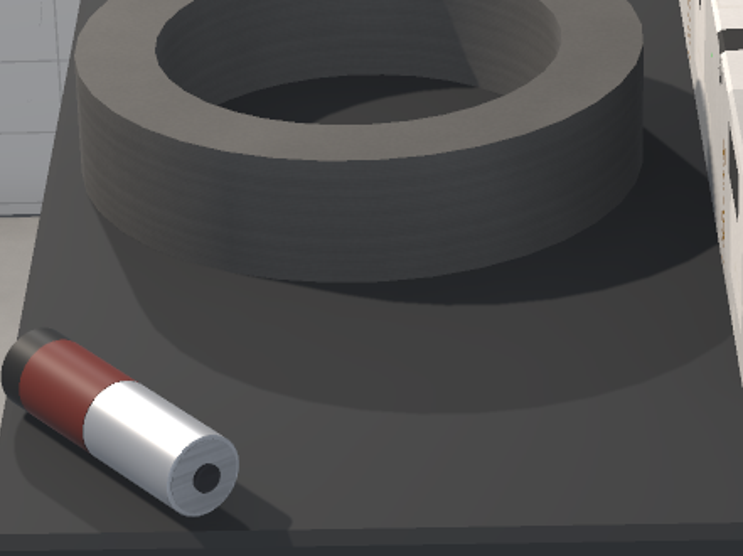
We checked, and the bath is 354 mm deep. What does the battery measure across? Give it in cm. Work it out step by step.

Depth ≈ 71.3 cm
Edge pixels: (96, 455), (142, 387)
Apparent span = √((142 - 96)² + (455 - 387)²) = 82 px
Focal length ≈ 4340 px
Real span = depth × apparent span / focal length = 71.3 × 82 / 4340 = 1.3 cm
